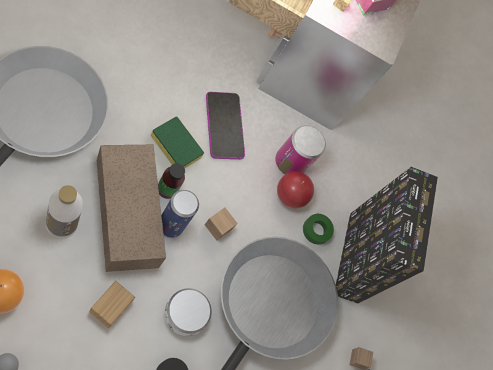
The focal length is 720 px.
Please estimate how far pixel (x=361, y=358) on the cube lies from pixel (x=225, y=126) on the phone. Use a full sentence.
From pixel (x=361, y=358) on the cube to pixel (x=225, y=126) on the phone it is 55 centimeters.
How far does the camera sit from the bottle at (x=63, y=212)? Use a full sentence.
The z-distance from the camera to the bottle at (x=63, y=212) is 124 centimeters.
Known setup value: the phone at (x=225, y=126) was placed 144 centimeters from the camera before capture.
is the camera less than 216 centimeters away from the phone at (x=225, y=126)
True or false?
True
